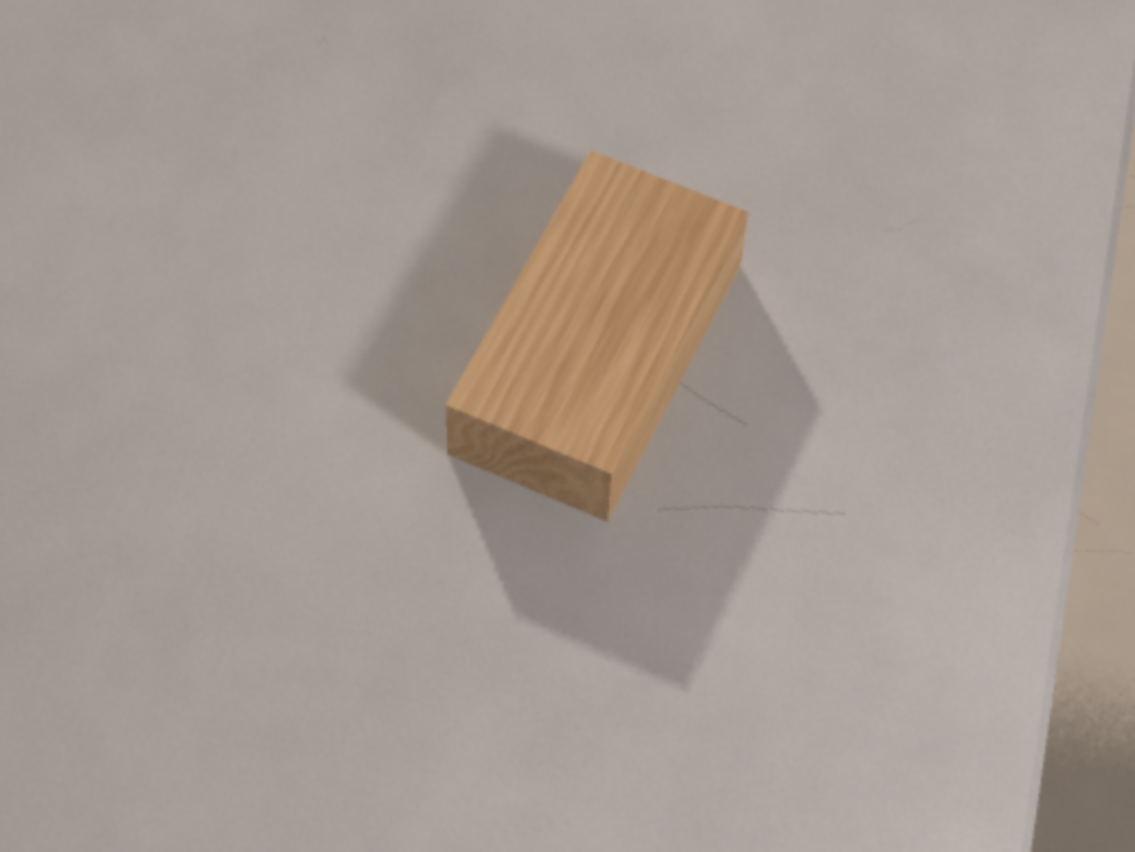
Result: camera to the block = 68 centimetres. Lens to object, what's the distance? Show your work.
Distance = 68.0 cm (given)
Answer: 68.0 cm
